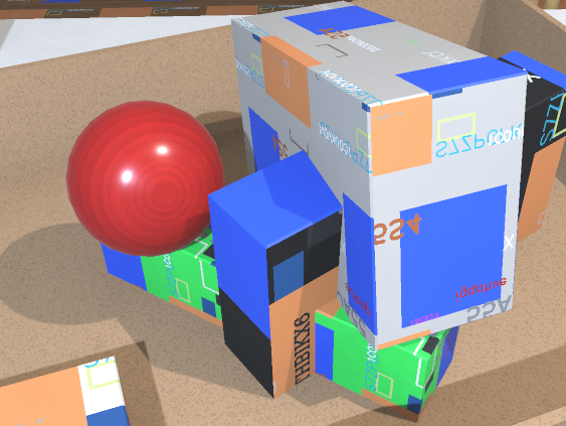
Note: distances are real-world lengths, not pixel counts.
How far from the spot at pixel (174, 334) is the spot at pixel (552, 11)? 43.5 cm
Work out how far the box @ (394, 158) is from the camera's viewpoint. 25.6 cm
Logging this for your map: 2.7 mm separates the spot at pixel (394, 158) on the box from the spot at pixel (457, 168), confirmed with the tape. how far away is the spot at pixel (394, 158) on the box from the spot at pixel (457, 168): About 2.7 cm, going by the photo. Is 2.7 mm a typo?
